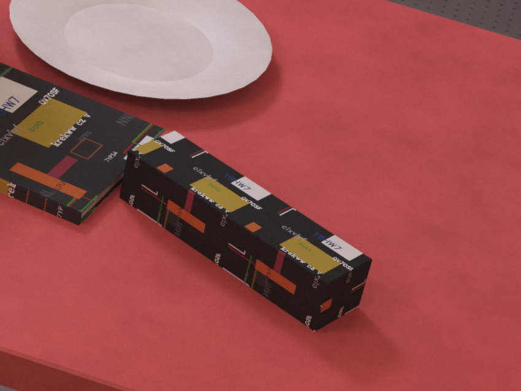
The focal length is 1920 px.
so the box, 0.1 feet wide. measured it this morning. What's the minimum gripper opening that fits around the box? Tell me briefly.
0.1 feet wide.

